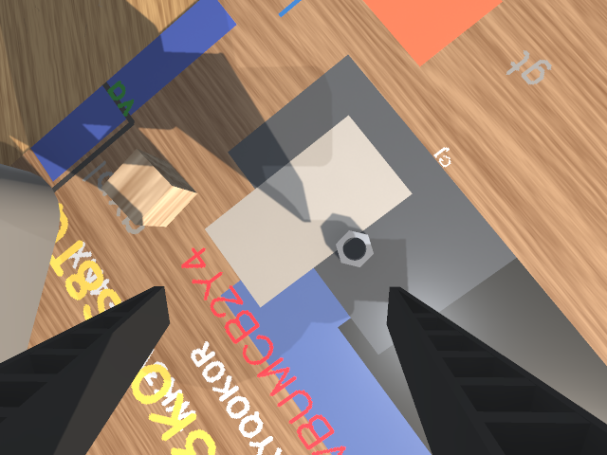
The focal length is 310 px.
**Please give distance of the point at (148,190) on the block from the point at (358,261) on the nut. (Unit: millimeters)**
83 mm.

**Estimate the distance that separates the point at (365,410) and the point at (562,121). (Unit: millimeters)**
135 mm.

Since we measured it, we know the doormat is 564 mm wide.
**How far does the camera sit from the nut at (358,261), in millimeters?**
120 mm.

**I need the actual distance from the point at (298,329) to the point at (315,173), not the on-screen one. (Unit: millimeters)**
65 mm.

